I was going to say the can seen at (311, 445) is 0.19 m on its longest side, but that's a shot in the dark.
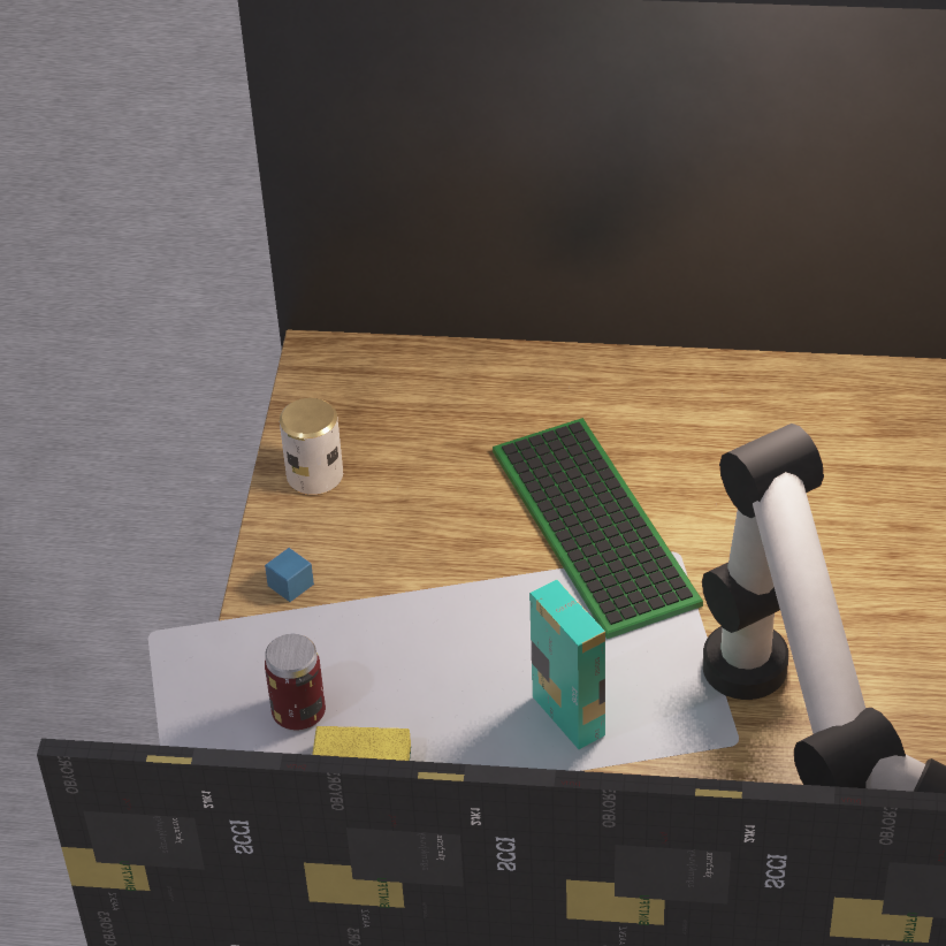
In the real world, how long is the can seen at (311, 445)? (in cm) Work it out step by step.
Distance ≈ 316.4 cm
Edges: (306, 398), (316, 494)
Apparent size = √((316 − 306)² + (494 − 398)²) = 97 px
Focal length ≈ 2470 px
Actual size = distance × apparent size ÷ focal length = 316.4 × 97 ÷ 2470 = 12.4 cm
